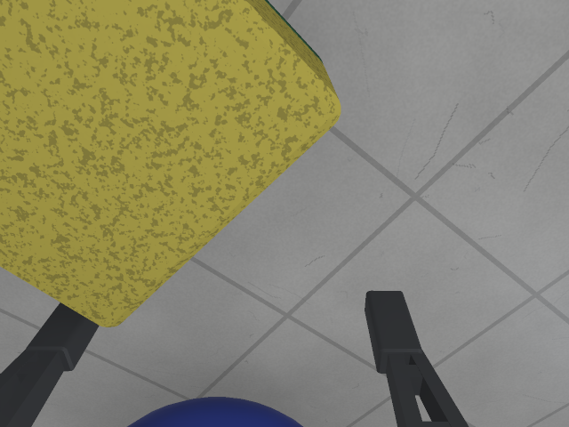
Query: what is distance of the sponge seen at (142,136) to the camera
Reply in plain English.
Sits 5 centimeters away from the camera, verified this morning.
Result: You said it's 5 centimeters.
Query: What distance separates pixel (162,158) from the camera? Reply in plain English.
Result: 5.1 centimeters.
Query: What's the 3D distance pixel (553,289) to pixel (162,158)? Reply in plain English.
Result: Straight line: 9.5 centimeters.
